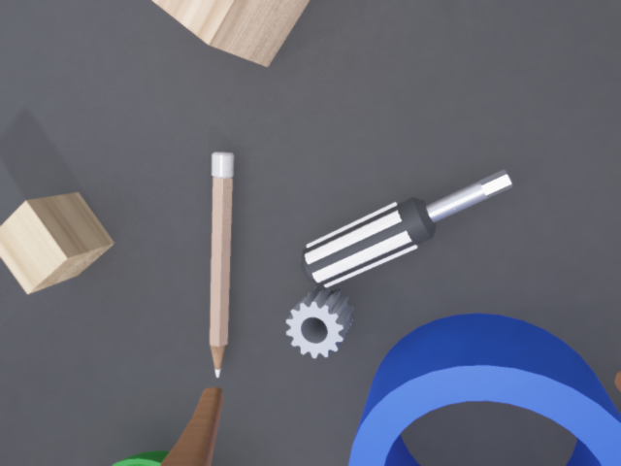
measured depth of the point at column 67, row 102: 23.5 cm
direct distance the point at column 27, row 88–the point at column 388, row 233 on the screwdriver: 20 cm
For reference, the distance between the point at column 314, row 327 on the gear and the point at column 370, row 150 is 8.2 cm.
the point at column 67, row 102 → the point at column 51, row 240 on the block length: 7.3 cm
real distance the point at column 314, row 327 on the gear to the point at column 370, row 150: 8.2 cm
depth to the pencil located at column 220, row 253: 21.6 cm
